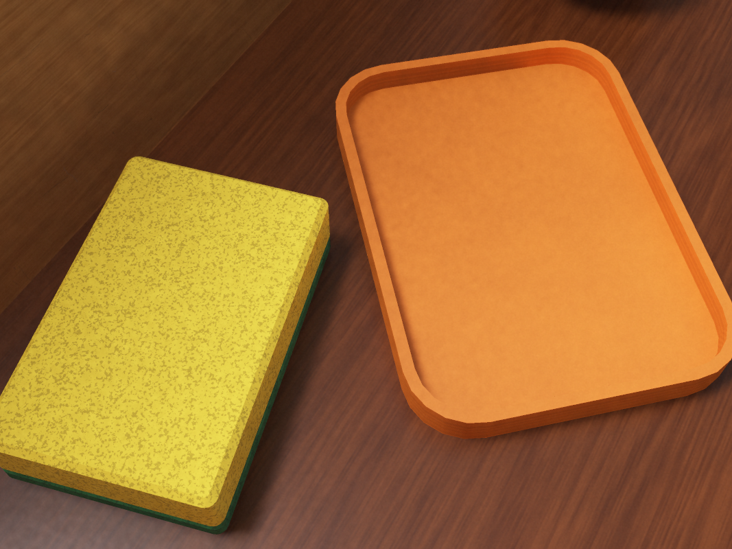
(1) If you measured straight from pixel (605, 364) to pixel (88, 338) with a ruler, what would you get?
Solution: about 15 centimeters
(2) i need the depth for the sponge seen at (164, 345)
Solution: about 25.6 centimeters
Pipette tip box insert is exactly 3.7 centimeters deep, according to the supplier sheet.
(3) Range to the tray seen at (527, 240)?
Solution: about 30.2 centimeters
